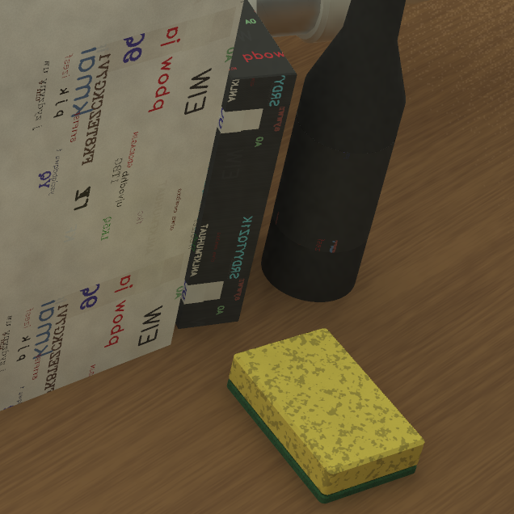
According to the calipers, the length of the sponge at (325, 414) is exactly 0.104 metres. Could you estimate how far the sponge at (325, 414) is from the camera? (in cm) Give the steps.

Real span ≈ 10.4 cm (as stated)
Edges: (269, 343), (381, 483)
Apparent span = √((381 - 269)² + (483 - 343)²) = 179 px
Focal length ≈ 2080 px
Depth = focal length × real span / apparent span = 2080 × 10.4 / 179 = 120.8 cm
